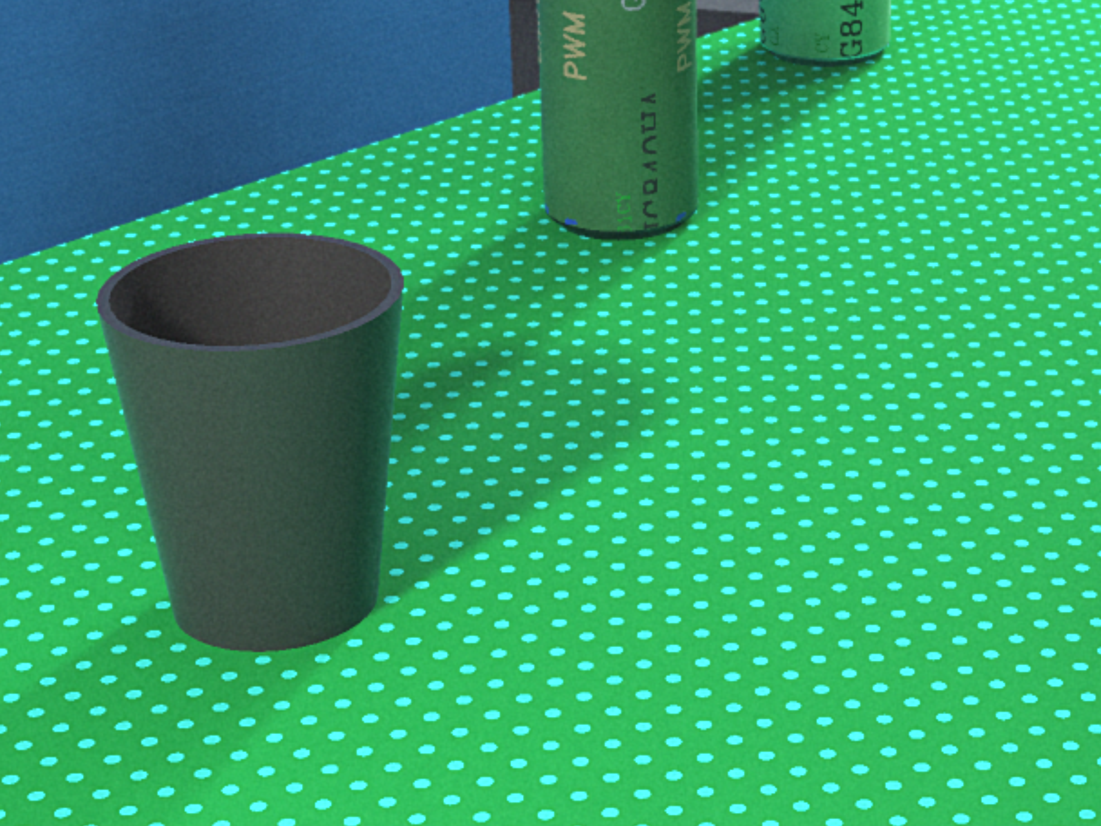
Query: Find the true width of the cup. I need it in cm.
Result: 6.3cm
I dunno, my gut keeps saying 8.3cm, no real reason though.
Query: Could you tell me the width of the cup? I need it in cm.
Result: 6.3cm
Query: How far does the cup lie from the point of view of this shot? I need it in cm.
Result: 68.2cm
